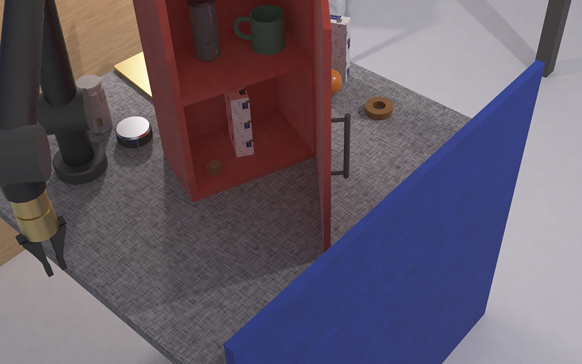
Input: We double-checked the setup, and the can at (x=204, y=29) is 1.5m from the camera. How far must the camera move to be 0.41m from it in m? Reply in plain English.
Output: That would be 1.09m.
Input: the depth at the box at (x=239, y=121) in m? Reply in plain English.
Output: Depth: 1.66m.
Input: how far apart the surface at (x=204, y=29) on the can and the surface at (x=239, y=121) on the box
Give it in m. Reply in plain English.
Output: 0.24m
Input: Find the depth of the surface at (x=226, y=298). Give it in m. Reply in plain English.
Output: The camera is 1.47m from the surface at (x=226, y=298).
